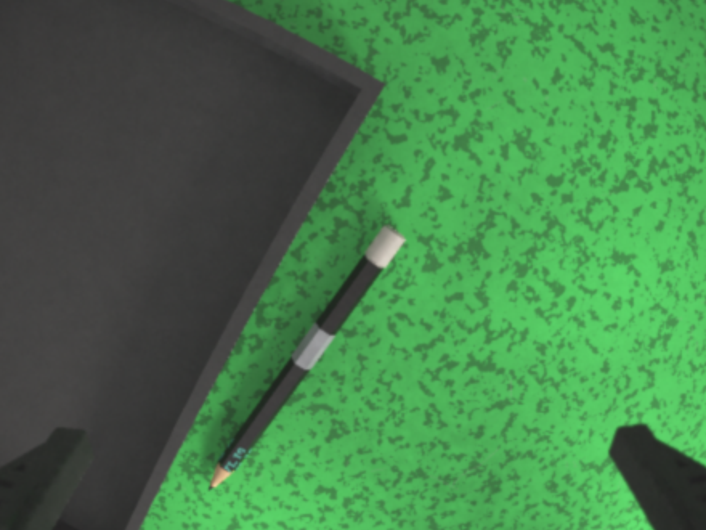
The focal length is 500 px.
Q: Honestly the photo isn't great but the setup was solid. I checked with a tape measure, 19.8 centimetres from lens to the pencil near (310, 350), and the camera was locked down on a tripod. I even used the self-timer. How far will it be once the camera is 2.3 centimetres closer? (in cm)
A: 17.5 centimetres.
